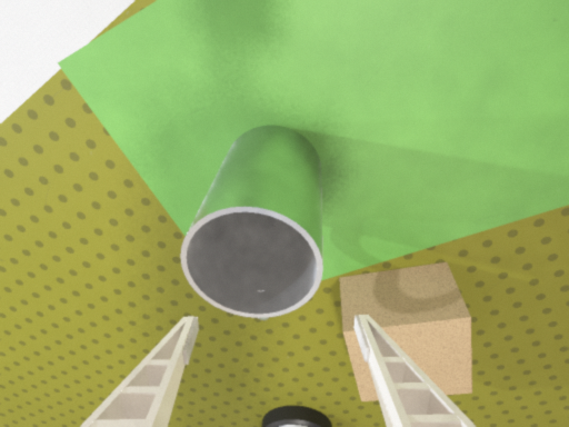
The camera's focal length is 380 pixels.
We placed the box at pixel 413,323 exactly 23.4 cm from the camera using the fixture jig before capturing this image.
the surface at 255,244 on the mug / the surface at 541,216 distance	18.4 cm.
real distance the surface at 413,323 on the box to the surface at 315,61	16.4 cm.
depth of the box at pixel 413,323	23.4 cm.
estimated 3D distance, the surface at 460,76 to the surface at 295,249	12.9 cm.
